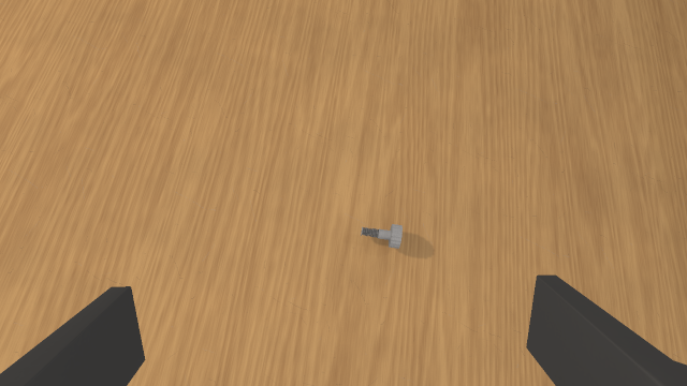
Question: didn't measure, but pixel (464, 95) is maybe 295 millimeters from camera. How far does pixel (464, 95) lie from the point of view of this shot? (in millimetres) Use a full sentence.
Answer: The distance between the lens and pixel (464, 95) is 348 millimeters.

